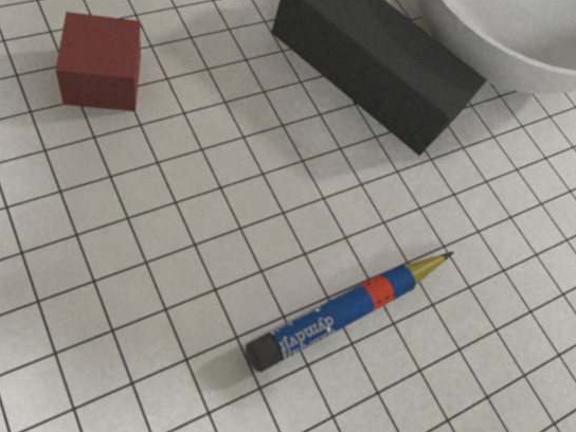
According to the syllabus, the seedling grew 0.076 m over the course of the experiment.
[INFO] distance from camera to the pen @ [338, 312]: 0.196 m
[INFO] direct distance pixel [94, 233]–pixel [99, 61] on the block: 0.066 m
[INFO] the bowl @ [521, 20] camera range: 0.303 m
